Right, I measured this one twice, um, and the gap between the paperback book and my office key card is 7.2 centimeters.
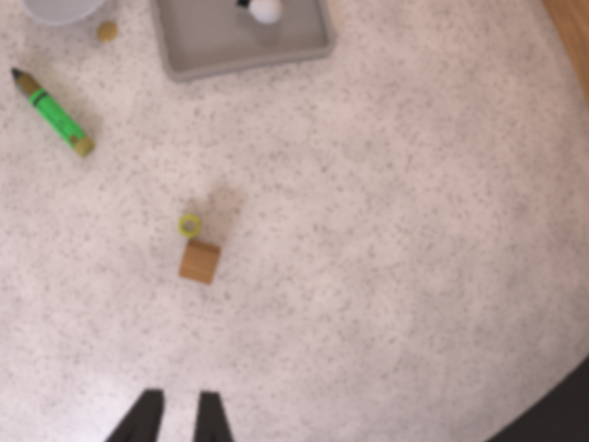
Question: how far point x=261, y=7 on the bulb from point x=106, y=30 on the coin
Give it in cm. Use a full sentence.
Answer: The vector from point x=261, y=7 on the bulb to point x=106, y=30 on the coin has a length of 14.4 centimeters.

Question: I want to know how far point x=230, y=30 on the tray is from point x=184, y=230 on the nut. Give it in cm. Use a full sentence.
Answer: Measured in 3D, the distance from point x=230, y=30 on the tray to point x=184, y=230 on the nut is 19 centimeters.

